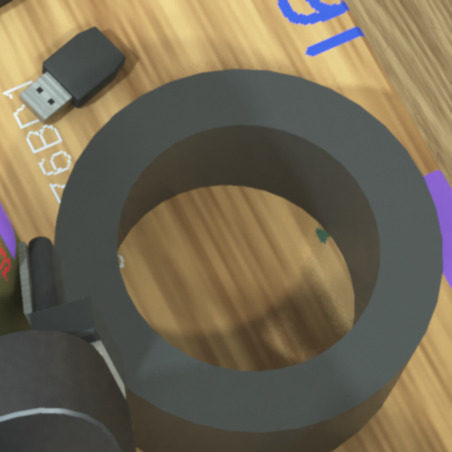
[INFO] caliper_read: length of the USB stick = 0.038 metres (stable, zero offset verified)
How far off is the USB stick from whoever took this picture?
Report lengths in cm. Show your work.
Real size ≈ 3.8 cm (given)
Endpoints: (30, 110), (112, 43)
Apparent size = √((112 − 30)² + (110 − 43)²) = 106 px
Focal length ≈ 2450 px
Depth = focal length × real size / apparent size = 2450 × 3.8 / 106 = 87.8 cm
